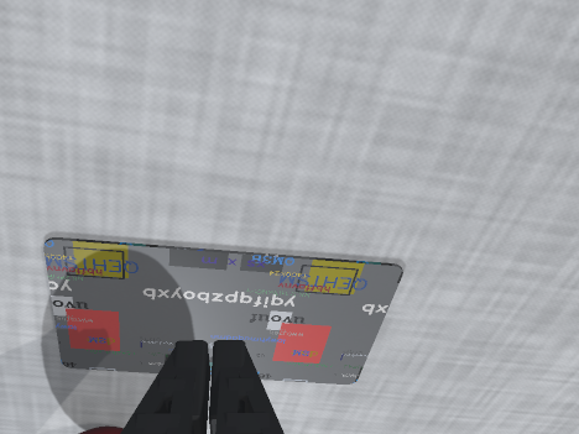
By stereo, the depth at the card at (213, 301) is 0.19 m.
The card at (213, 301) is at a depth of 0.19 m.
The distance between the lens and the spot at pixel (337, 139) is 0.15 m.
